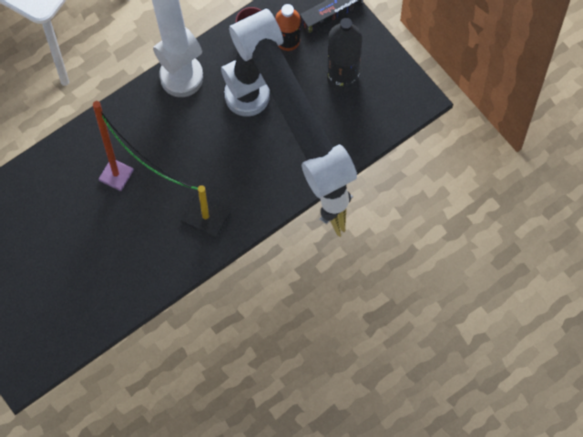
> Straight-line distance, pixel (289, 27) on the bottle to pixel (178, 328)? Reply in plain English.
In the real scene, pixel (289, 27) on the bottle and pixel (178, 328) are separated by 3.7 feet, point to point.
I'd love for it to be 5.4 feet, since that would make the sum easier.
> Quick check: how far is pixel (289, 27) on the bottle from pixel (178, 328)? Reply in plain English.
A straight line from pixel (289, 27) on the bottle to pixel (178, 328) would be 3.7 feet long.
